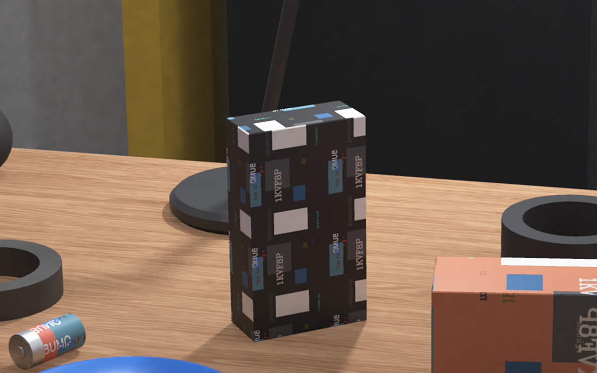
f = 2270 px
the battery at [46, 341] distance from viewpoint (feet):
5.2
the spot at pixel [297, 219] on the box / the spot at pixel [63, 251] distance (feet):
0.9
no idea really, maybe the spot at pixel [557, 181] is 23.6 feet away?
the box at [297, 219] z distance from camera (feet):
5.3
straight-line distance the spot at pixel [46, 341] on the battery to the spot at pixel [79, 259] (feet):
0.7
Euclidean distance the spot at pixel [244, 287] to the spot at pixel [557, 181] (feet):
5.6
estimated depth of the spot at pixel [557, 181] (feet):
10.8
